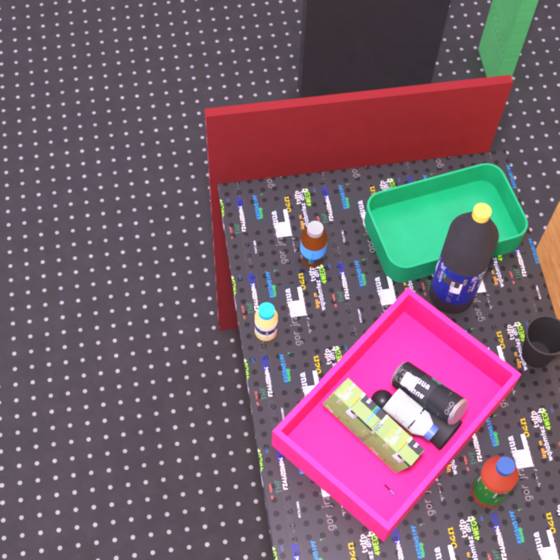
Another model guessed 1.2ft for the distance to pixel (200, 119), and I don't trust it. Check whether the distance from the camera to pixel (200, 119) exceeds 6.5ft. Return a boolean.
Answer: True
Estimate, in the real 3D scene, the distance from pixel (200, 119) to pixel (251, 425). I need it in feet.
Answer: 3.4
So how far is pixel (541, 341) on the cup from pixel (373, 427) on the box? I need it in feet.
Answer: 1.4
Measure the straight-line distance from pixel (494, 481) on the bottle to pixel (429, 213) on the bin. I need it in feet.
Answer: 2
